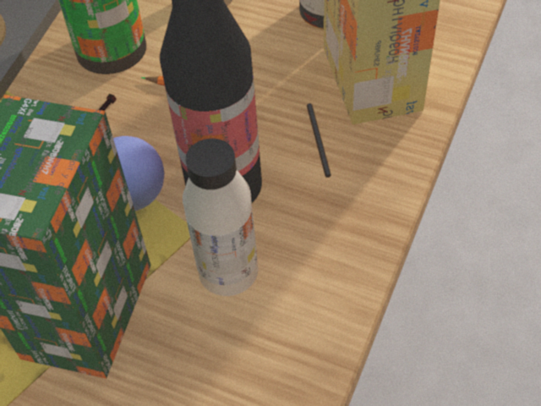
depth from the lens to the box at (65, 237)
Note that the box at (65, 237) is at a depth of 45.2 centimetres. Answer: 45.2 centimetres.
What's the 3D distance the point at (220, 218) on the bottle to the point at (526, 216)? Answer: 94.2 centimetres.
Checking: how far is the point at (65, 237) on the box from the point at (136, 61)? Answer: 31.7 centimetres.
